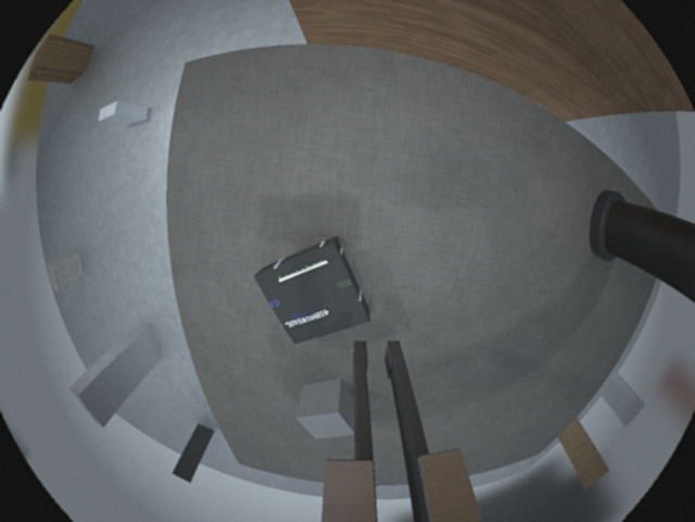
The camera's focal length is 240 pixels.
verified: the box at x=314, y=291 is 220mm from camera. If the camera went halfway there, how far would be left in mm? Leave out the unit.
110
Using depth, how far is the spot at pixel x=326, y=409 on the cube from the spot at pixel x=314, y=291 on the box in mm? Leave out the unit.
153
